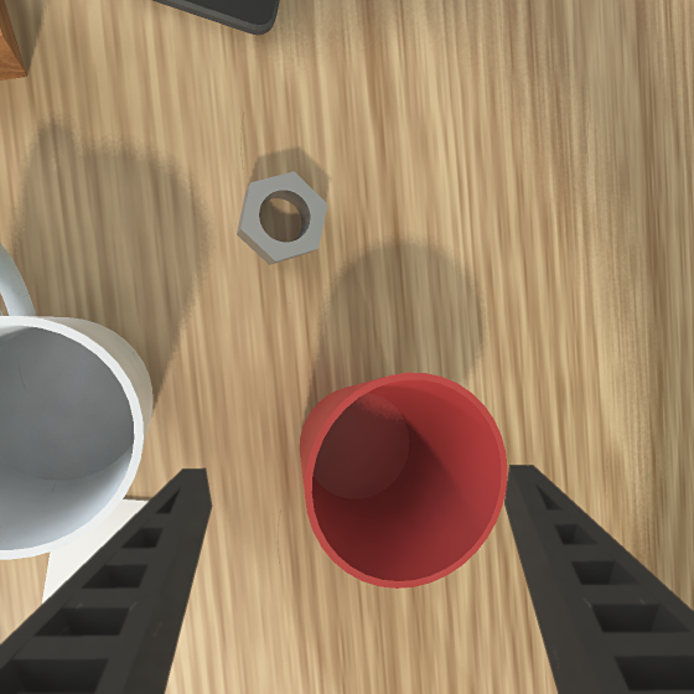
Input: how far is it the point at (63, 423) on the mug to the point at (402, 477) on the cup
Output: 17.2 cm.
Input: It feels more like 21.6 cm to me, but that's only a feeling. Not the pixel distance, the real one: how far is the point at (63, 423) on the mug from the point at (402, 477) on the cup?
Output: 17.2 cm.
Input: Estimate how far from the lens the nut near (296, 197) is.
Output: 29.5 cm.
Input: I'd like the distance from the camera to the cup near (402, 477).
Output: 32.4 cm.
